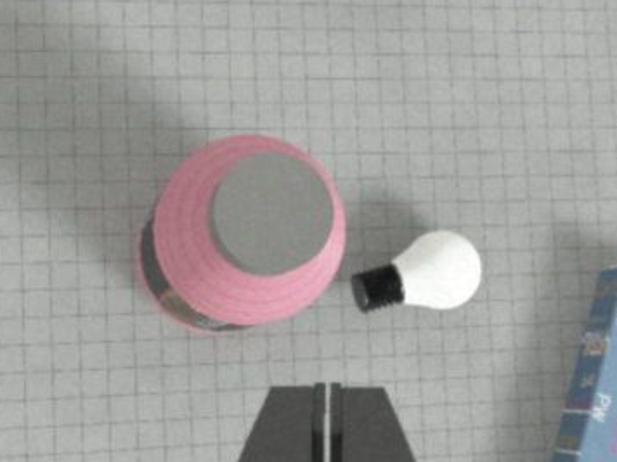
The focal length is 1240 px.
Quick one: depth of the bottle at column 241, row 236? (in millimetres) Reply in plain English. Looks like 302 mm.
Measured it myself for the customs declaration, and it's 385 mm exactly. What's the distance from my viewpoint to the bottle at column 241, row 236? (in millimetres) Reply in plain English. From what you told me, 385 mm.
